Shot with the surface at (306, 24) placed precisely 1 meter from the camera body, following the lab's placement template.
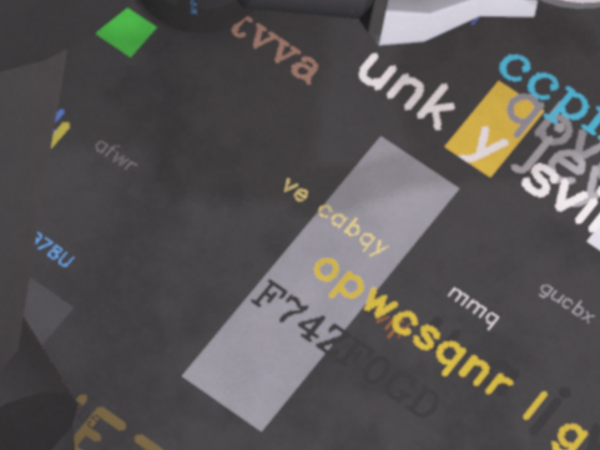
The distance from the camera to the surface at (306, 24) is 1 meter.
